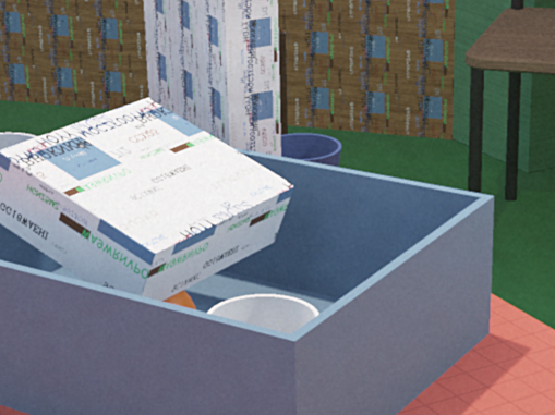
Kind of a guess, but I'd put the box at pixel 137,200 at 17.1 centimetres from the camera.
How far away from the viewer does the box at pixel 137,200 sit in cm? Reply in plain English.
The camera sees the box at pixel 137,200 at a depth of 122 centimetres.

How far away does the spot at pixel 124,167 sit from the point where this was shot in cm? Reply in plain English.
Measured from the camera, the spot at pixel 124,167 is 125.9 centimetres away.

